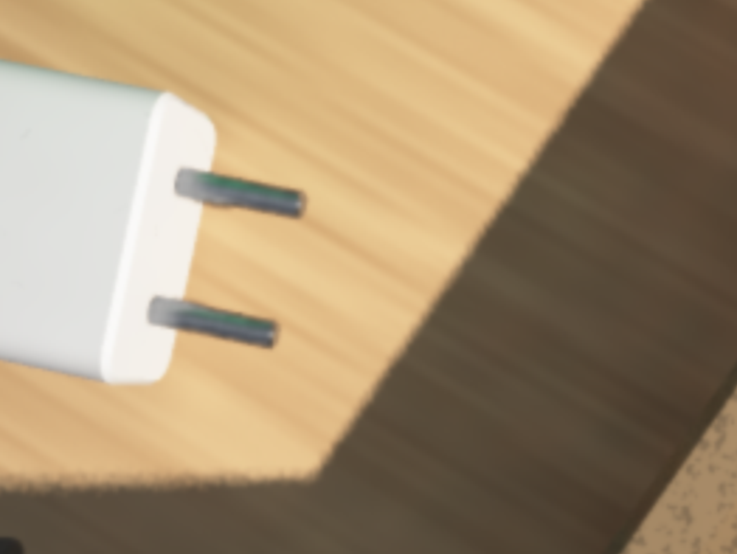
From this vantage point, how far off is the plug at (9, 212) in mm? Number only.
189

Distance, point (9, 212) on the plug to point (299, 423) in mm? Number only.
51

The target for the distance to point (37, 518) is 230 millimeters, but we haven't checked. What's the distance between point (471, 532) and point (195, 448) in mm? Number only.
44

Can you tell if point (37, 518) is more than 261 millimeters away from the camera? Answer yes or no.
no

